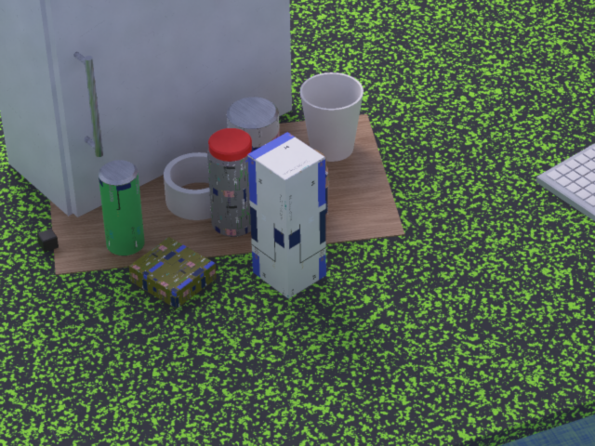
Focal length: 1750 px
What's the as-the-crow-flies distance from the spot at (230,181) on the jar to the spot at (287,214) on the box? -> 0.15 m.
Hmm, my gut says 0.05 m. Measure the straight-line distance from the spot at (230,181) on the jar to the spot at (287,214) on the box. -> 0.15 m.
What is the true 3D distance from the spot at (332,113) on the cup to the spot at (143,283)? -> 0.38 m.
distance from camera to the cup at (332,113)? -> 2.5 m.
